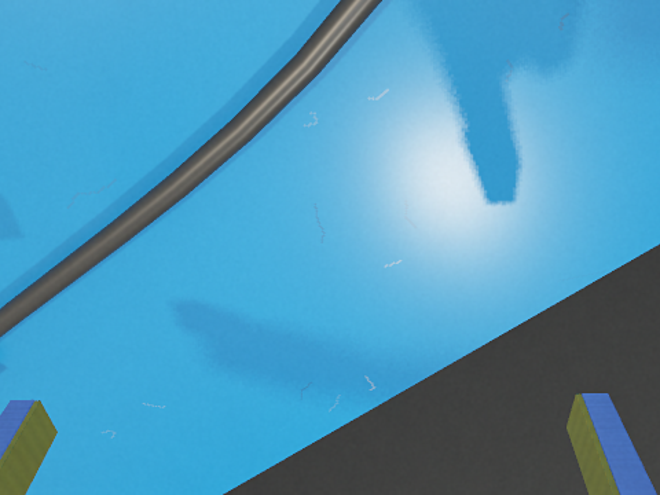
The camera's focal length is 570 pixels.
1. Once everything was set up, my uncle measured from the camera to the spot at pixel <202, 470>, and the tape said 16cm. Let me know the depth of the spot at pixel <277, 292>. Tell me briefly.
That's 12.2cm.
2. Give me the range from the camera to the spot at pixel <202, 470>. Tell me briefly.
16cm from the camera.
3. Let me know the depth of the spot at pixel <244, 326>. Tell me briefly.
The camera is 12.7cm from the spot at pixel <244, 326>.
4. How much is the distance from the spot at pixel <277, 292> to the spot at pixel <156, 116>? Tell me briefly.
It comes to 4.3cm.
